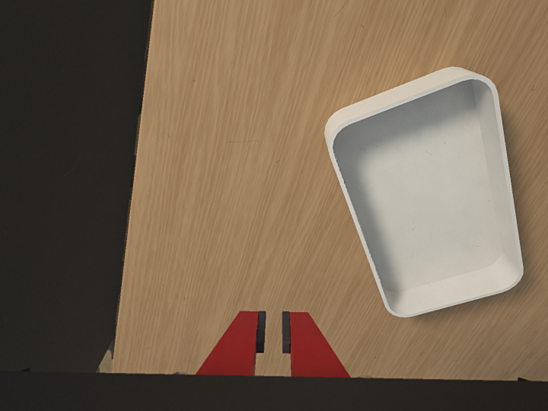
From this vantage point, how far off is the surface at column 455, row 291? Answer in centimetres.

approximately 33 cm

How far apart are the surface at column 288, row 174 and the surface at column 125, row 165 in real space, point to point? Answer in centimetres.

approximately 102.9 cm

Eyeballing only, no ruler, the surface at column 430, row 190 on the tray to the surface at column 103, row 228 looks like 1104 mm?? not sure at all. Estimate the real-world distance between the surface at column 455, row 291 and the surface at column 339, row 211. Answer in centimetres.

approximately 12.4 cm

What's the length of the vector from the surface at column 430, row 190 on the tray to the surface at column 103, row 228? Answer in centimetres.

approximately 106.9 cm

